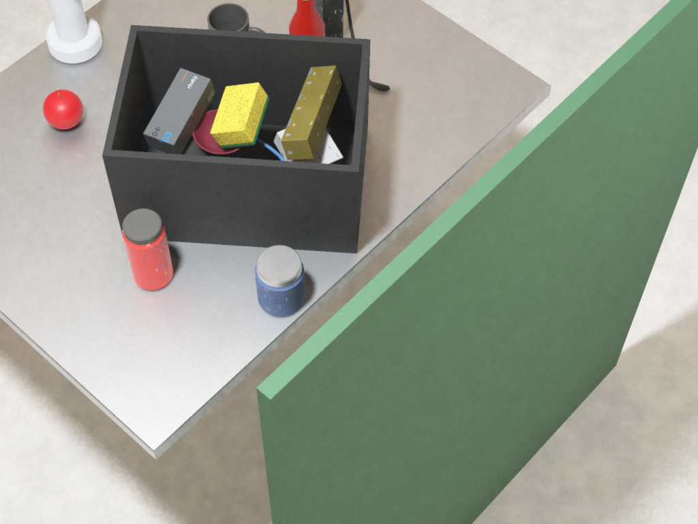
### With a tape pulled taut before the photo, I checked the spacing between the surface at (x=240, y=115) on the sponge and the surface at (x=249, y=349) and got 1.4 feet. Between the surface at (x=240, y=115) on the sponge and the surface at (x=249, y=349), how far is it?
1.4 feet

